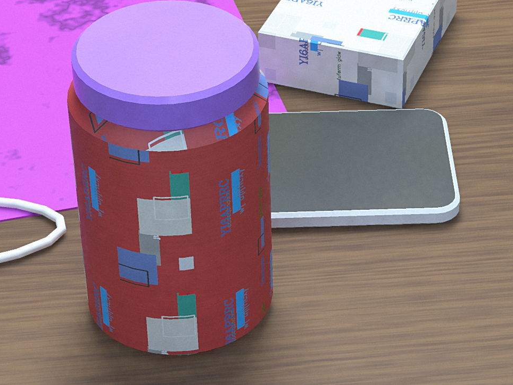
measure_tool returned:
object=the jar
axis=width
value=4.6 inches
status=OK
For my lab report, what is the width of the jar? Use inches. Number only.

4.6

